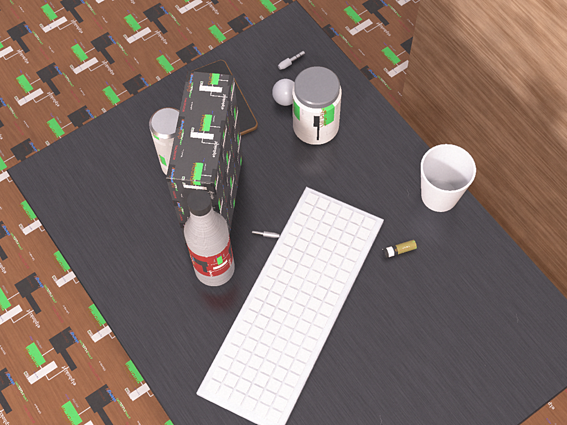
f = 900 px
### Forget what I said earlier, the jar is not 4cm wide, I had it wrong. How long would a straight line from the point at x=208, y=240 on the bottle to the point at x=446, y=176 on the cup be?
41cm

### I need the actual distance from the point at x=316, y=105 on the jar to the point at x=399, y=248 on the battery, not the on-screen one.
25cm

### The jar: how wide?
7cm

